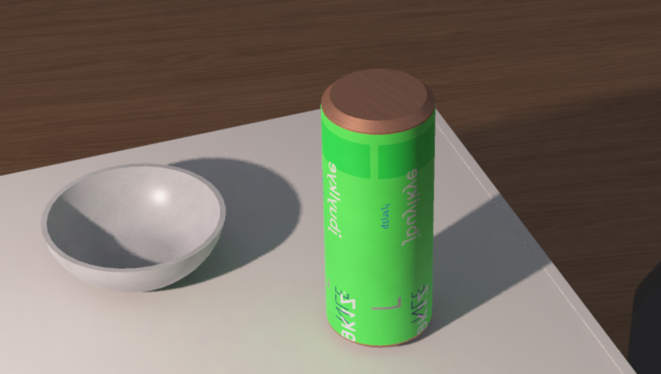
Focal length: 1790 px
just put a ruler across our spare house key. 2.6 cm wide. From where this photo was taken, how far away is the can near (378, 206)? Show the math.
Actual span ≈ 5.2 cm
Edges: (323, 208), (433, 208)
Span in pixels = 433 - 323 = 110 px
Distance from the camera = focal length × actual span / span in pixels = 1790 × 5.2 / 110 = 84.6 cm
